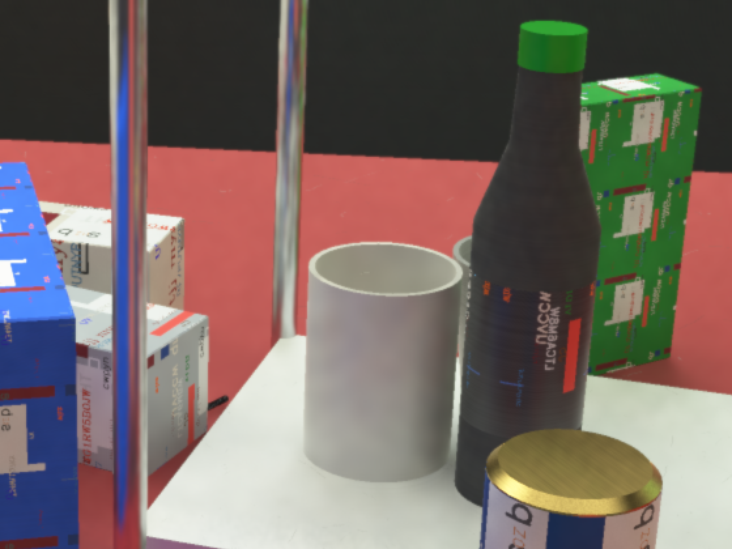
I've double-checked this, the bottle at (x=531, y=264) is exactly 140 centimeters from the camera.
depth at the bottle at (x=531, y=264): 140 centimeters
